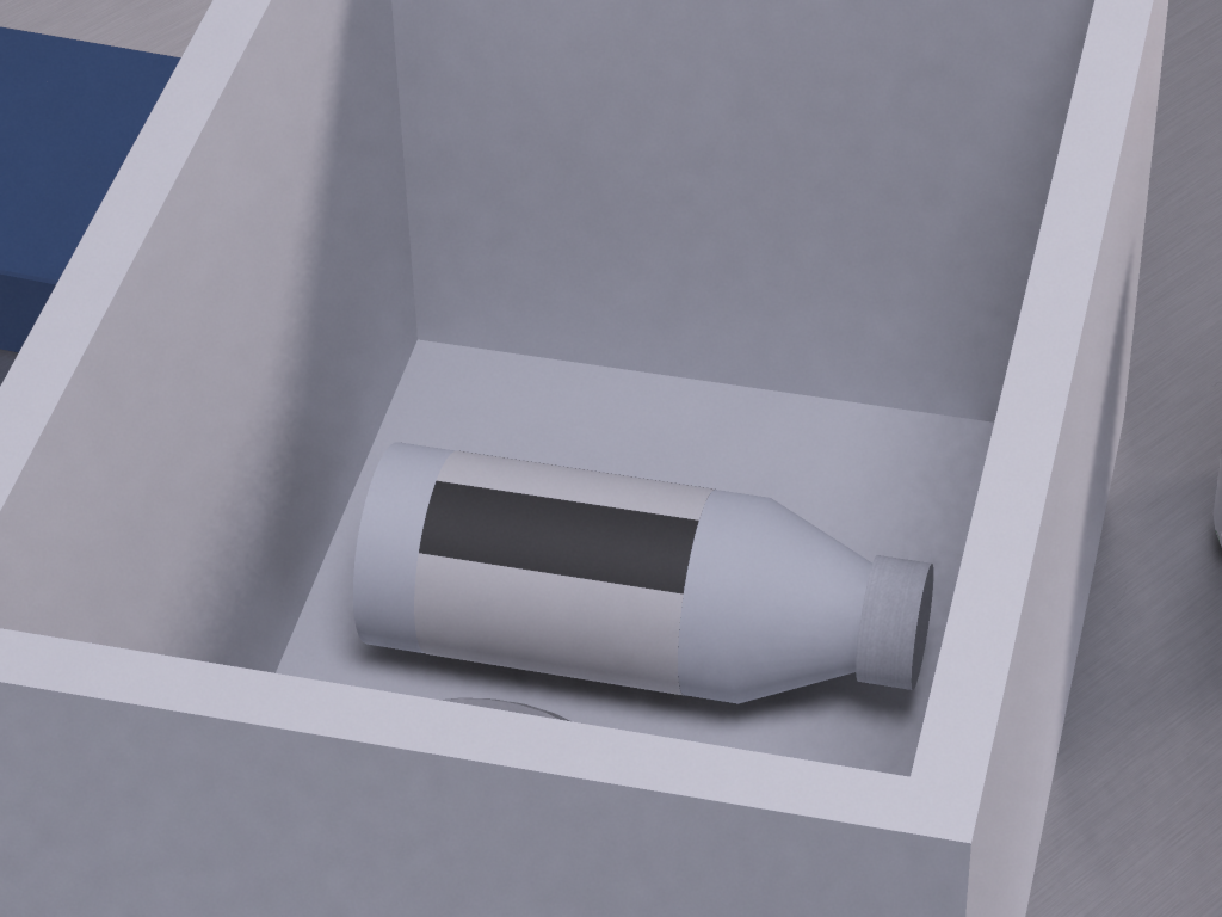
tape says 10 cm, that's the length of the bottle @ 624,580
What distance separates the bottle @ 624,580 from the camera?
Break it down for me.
Actual size: about 10.0 cm (as stated)
Endpoints: (358, 539), (927, 627)
Size in pixels = sqrt((927 - 358)^2 + (627 - 539)^2) = 576 px
Focal length: about 3490 px
Distance = focal length * actual size / size in pixels = 3490 * 10.0 / 576 = 60.6 cm
